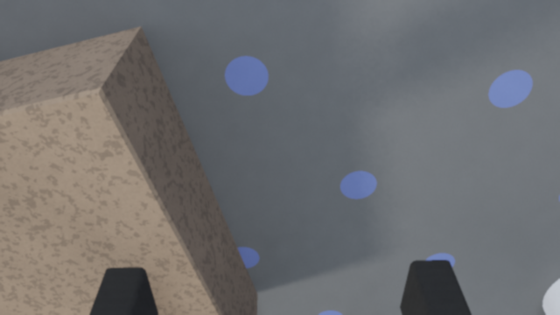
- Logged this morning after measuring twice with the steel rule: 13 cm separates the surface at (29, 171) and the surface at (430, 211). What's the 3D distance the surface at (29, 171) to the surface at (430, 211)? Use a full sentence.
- The surface at (29, 171) and the surface at (430, 211) are 13 cm apart.
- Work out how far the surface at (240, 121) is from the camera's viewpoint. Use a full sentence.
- The surface at (240, 121) sits 14 cm from the camera.
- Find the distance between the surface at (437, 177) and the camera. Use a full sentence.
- The surface at (437, 177) is at a depth of 15.5 cm.
